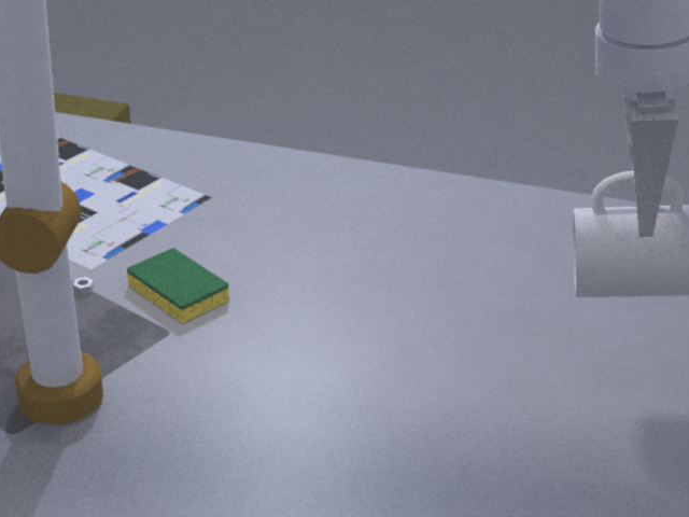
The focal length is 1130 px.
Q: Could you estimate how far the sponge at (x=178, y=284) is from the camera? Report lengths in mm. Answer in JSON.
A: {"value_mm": 1234}
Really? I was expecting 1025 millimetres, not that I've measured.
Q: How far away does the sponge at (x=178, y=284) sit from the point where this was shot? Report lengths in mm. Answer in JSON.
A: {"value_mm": 1234}
